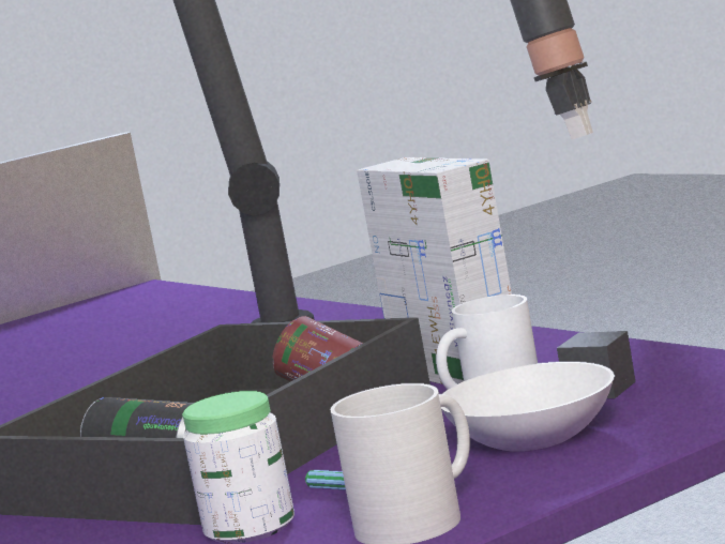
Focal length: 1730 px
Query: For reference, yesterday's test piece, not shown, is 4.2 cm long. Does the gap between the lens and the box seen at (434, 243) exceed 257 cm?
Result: No.
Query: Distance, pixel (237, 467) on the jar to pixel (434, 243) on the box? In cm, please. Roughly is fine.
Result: 42 cm.
